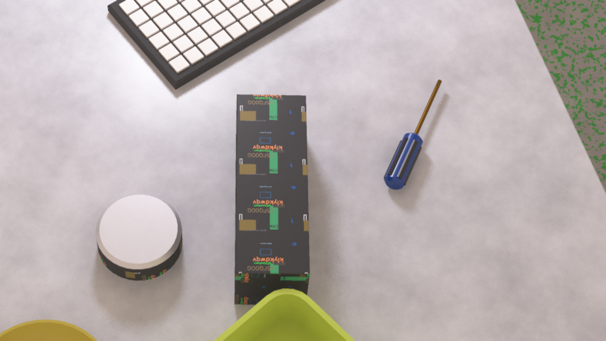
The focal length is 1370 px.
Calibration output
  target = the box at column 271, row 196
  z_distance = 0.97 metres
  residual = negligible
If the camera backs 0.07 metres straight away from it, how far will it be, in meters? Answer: It works out to 1.04 metres.
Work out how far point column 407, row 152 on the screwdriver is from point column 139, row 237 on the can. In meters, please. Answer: As the crow flies, point column 407, row 152 on the screwdriver to point column 139, row 237 on the can is 0.21 metres.
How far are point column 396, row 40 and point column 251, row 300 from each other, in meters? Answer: The vector from point column 396, row 40 to point column 251, row 300 has a length of 0.26 metres.
